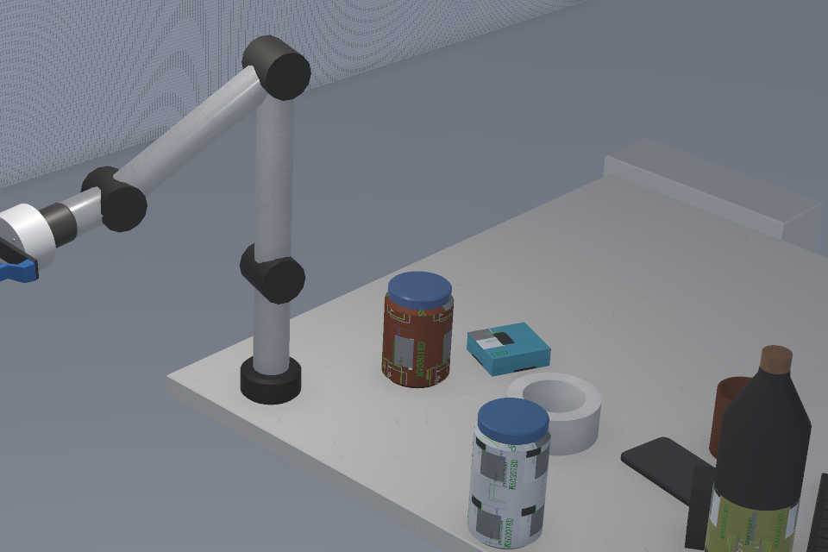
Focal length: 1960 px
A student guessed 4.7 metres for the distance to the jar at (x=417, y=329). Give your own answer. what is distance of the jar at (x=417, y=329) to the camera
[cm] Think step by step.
True span ≈ 14.3 cm
Opposite edges: (415, 387), (420, 272)
Span in pixels = √((420 - 415)² + (387 - 272)²) = 115 px
Depth = focal length · true span / span in pixels = 1960 · 14.3 / 115 = 243.7 cm
